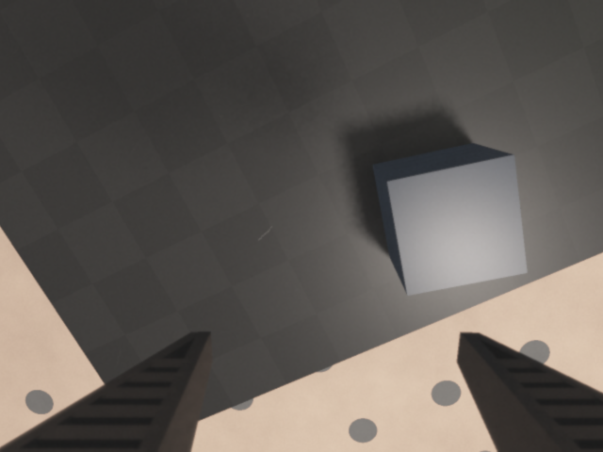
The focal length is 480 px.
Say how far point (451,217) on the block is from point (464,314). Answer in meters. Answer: 0.092 m
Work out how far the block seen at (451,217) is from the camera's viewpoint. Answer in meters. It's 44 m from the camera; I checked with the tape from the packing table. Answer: It looks closer to 0.202 m, so I'd double-check that 44 m.
